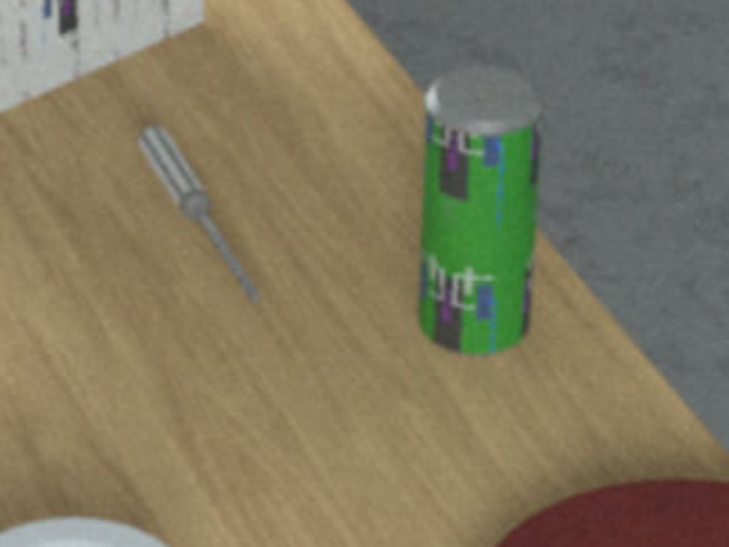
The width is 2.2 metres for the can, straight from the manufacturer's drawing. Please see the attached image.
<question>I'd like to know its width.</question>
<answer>Roughly 0.05 metres. The 2.2 metres figure must have the wrong number or unit.</answer>
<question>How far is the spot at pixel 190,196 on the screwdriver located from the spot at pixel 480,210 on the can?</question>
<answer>~0.19 metres</answer>
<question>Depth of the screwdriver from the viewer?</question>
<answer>~1.74 metres</answer>
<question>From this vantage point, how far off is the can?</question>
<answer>~1.6 metres</answer>
